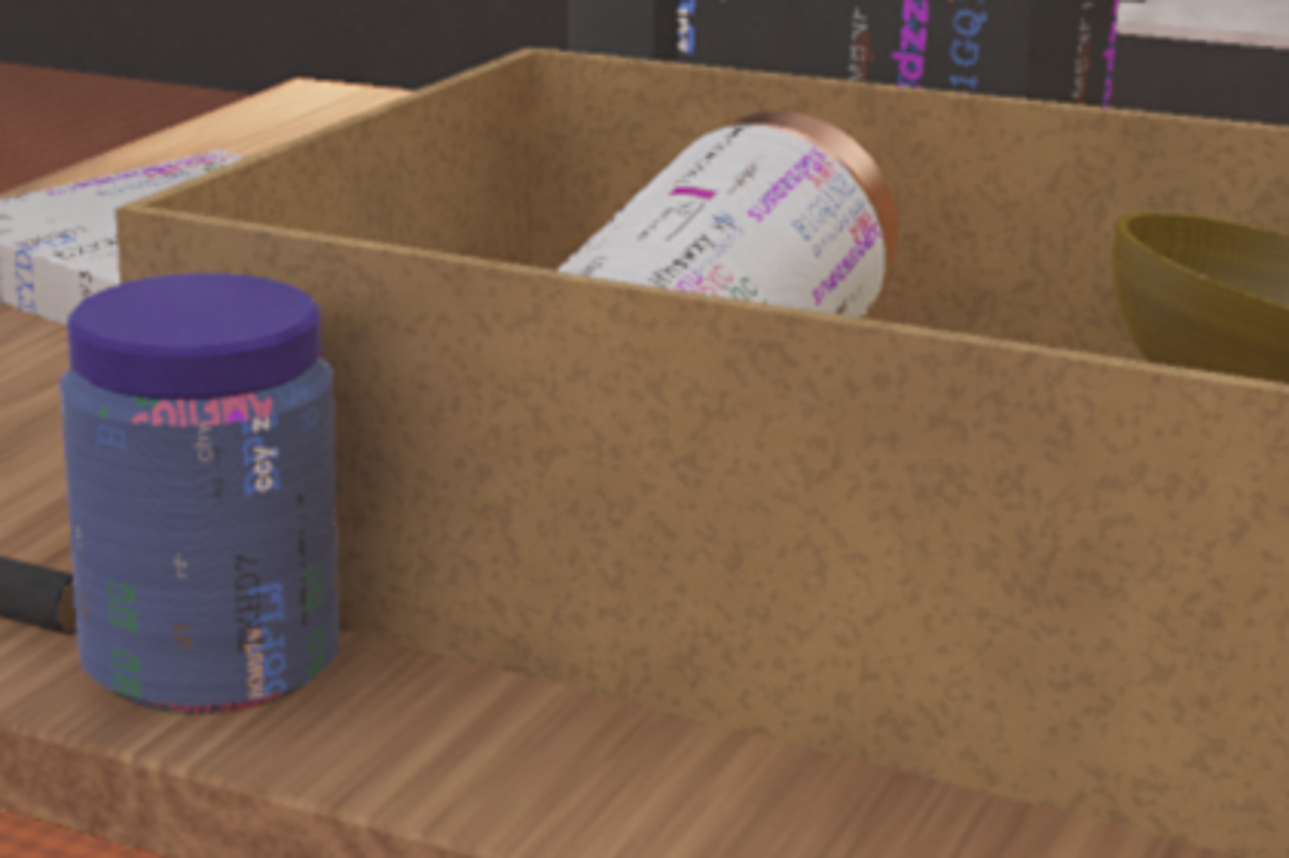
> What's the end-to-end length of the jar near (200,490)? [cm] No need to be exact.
12
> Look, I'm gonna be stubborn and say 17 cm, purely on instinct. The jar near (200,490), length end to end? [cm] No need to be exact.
12
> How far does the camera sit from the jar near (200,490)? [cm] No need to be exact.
62
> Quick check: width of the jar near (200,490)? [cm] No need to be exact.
7
